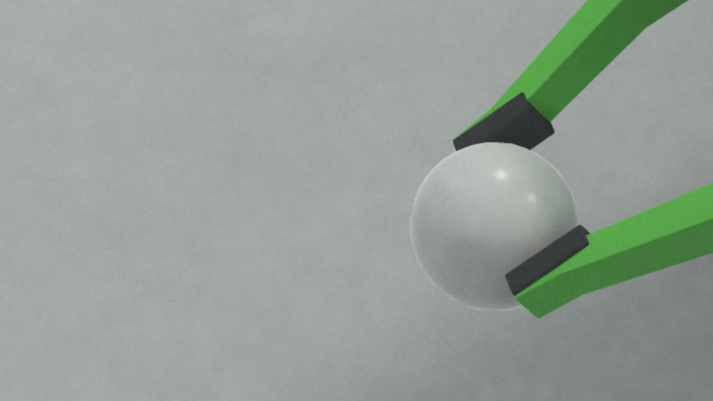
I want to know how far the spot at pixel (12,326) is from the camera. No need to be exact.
163 cm
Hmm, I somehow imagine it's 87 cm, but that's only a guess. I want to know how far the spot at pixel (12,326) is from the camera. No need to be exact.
163 cm
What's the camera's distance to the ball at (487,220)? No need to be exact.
72 cm
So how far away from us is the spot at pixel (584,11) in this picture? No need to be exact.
76 cm
